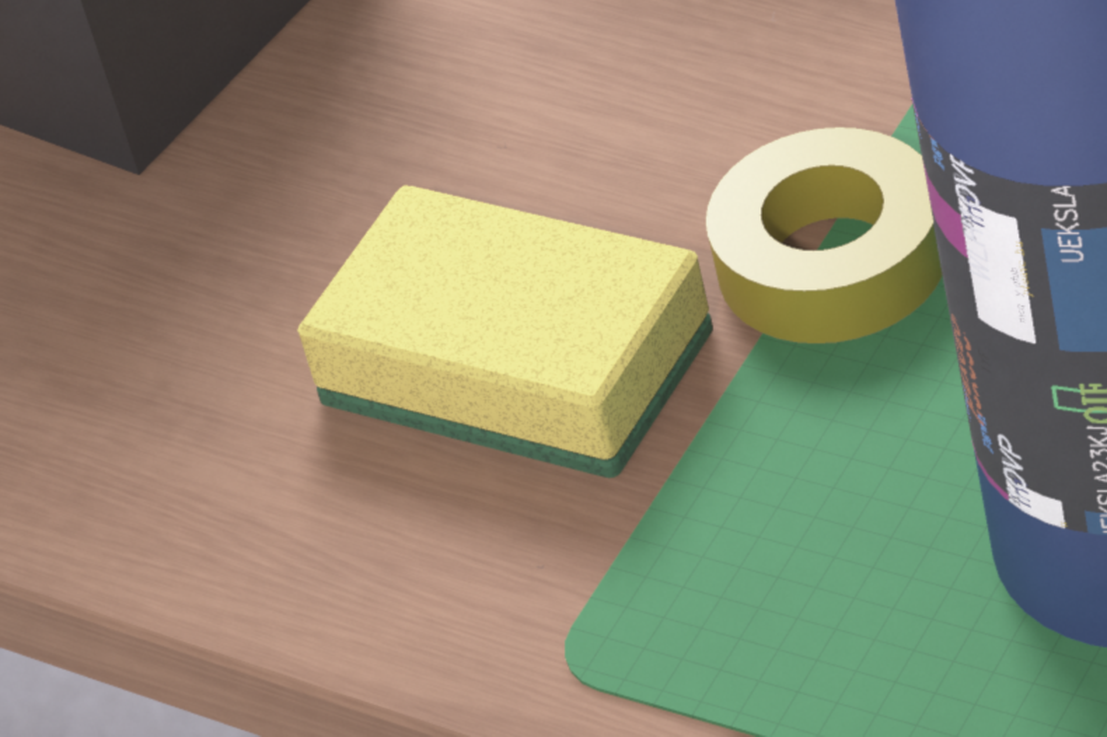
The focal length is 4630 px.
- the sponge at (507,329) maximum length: 9.4 cm
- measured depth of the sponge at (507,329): 116.1 cm
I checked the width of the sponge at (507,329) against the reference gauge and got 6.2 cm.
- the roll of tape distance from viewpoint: 116.3 cm
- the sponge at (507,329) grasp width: 6.2 cm
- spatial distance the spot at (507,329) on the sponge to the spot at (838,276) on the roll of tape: 8.4 cm
